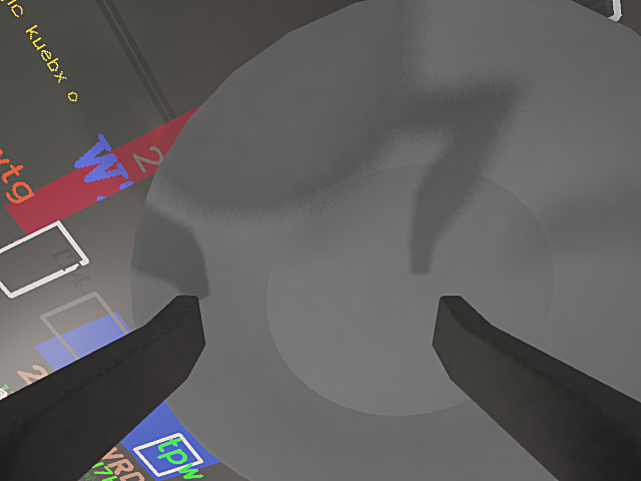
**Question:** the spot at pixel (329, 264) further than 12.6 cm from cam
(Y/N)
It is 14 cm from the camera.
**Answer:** Y

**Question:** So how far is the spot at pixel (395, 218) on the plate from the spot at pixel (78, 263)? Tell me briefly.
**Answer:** 15.7 cm

